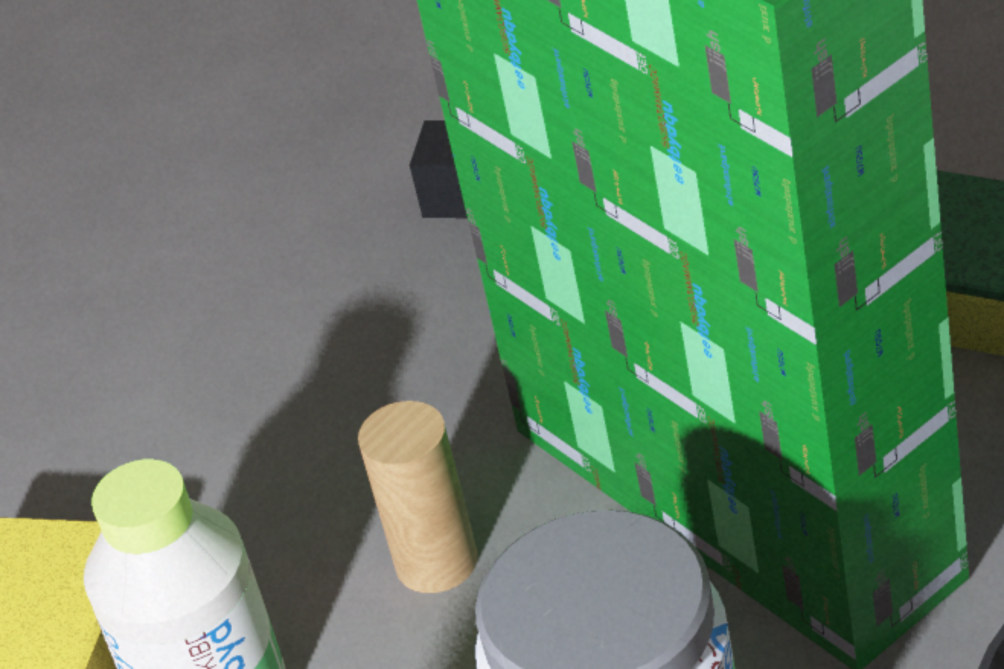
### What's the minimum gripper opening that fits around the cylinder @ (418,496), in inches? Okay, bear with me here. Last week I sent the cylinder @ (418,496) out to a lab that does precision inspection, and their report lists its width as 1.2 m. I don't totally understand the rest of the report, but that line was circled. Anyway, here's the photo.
It looks closer to 1.2 in, so I'd double-check that 1.2 m.

